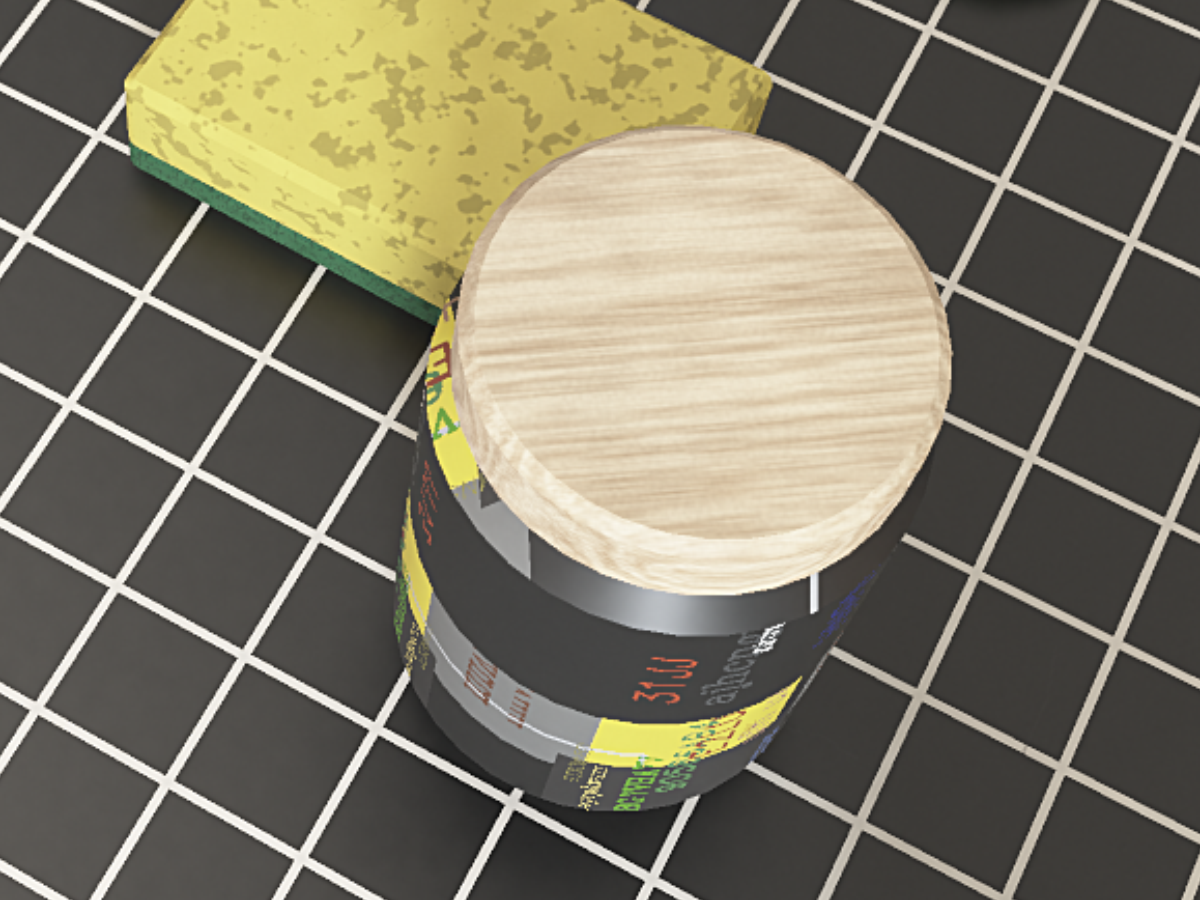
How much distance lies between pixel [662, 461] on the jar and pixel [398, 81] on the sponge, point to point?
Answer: 134 mm.
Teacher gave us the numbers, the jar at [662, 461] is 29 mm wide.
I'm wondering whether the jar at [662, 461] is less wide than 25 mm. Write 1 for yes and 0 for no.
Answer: 0
